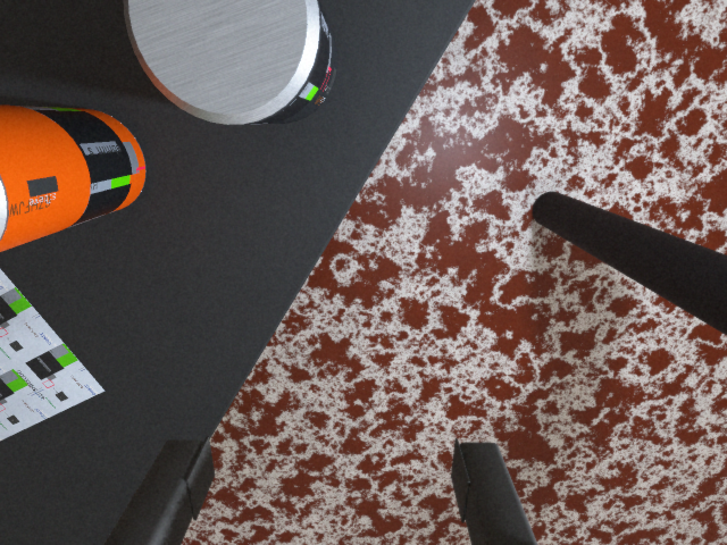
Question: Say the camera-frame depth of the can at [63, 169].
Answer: 20 cm.

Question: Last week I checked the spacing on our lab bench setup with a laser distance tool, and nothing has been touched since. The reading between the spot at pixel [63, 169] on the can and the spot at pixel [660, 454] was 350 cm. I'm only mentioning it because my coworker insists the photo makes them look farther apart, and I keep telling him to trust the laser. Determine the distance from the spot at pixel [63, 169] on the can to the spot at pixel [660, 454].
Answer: 350 cm.

